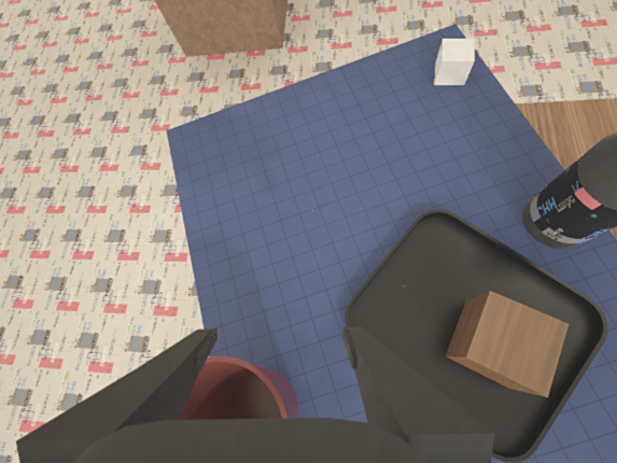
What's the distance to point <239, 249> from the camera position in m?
0.329 meters
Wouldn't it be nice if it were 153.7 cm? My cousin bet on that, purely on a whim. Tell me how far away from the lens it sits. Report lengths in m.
0.329 meters
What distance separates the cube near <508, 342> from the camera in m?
0.219 meters
